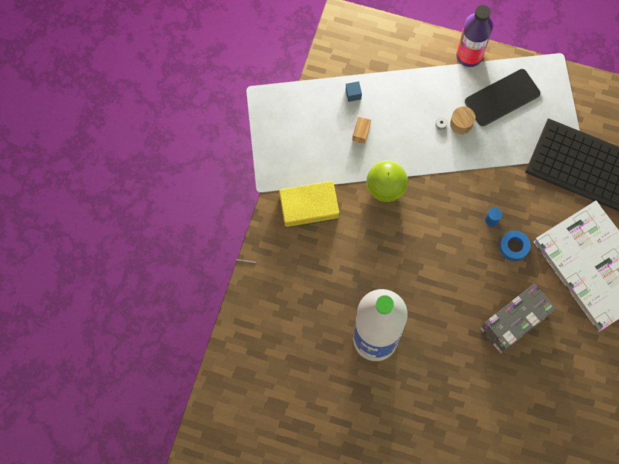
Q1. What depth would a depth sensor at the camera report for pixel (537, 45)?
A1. 3 meters

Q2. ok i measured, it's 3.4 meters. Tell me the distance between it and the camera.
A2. 3.4 meters

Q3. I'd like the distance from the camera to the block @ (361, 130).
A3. 2.29 meters

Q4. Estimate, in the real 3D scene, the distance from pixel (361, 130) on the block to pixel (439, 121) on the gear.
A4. 0.19 meters

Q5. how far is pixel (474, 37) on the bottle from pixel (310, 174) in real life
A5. 0.49 meters

